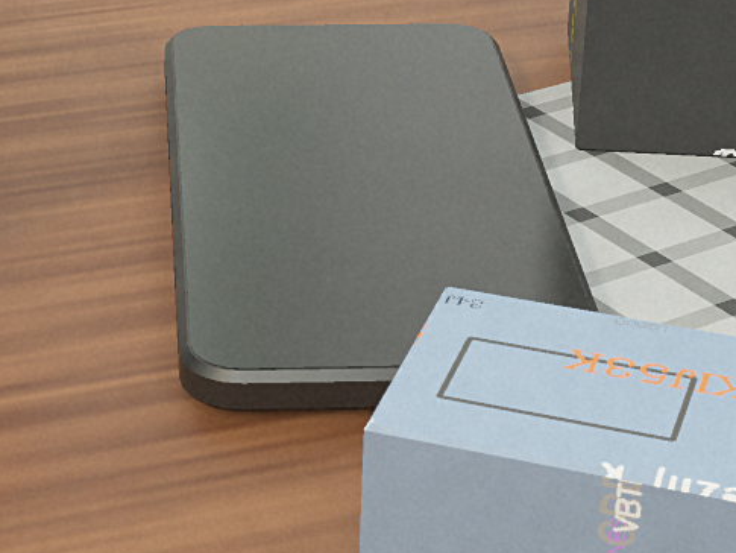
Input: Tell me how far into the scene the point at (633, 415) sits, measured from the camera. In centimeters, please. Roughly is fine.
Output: Approximately 33 cm.
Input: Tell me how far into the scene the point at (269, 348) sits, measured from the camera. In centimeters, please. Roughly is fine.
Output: Approximately 40 cm.
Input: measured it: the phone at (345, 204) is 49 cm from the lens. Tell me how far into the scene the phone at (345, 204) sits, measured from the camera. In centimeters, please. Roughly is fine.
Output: 49 cm.
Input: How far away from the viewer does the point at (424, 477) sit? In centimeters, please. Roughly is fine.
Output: Approximately 36 cm.
